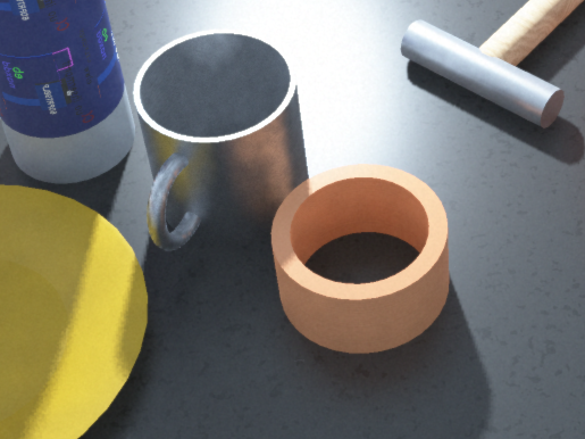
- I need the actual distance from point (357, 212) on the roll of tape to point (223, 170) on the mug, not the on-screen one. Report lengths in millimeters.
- 85 mm
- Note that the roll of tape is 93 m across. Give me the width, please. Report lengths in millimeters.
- It looks closer to 93 mm, so I'd double-check that 93 m.
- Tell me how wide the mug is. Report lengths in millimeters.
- 87 mm
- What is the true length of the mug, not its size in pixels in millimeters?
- 125 mm
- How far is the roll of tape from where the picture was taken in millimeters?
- 847 mm
